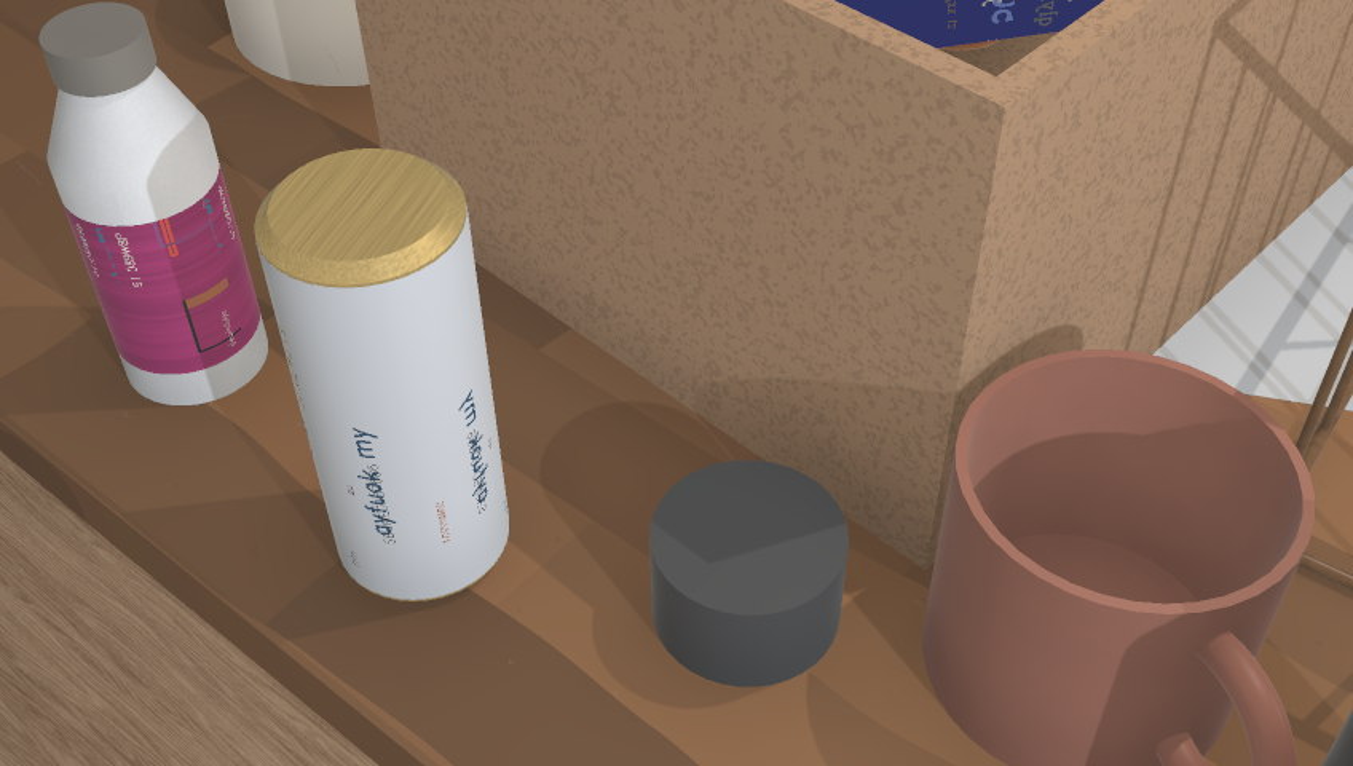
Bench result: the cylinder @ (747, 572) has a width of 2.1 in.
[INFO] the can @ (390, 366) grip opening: 2 in
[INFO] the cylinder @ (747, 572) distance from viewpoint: 16.6 in
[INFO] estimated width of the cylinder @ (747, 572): 2.1 in
